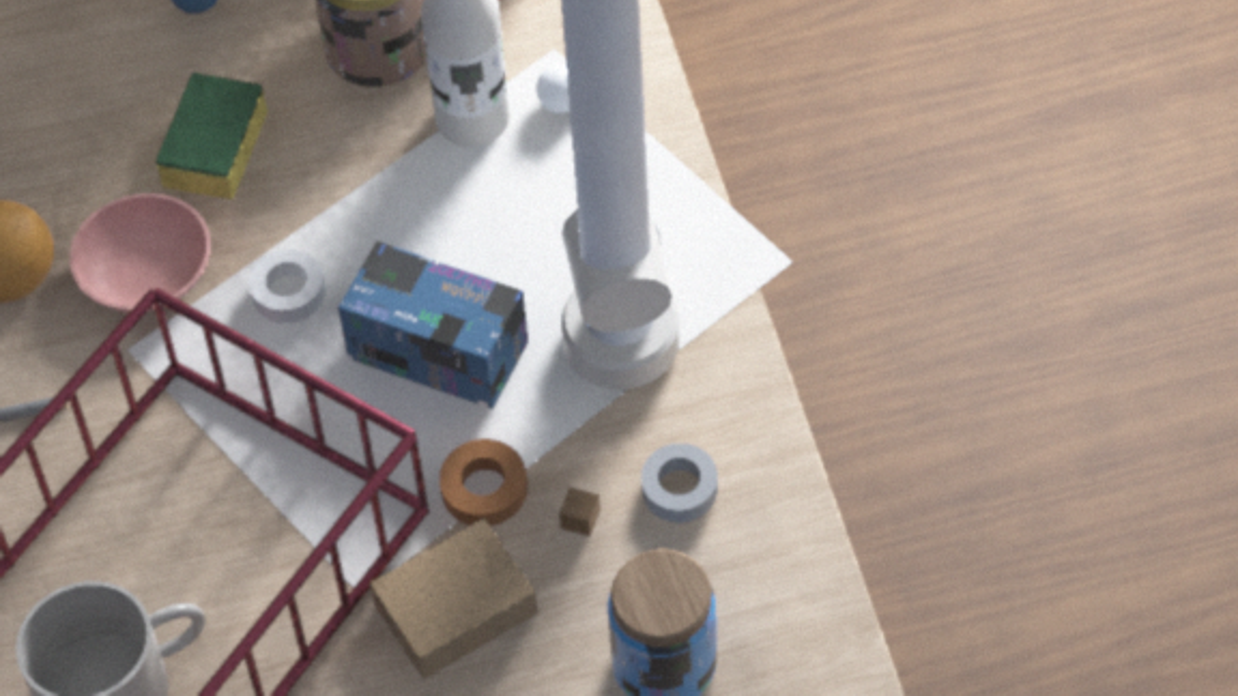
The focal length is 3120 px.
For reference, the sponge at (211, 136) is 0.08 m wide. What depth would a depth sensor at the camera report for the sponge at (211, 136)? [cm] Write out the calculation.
Actual size = 8.0 cm (as stated)
Opposite edges: (173, 120), (249, 150)
Apparent size = √((249 − 173)² + (150 − 120)²) = 82 px
Depth = focal length × actual size / apparent size = 3120 × 8.0 / 82 = 304.4 cm
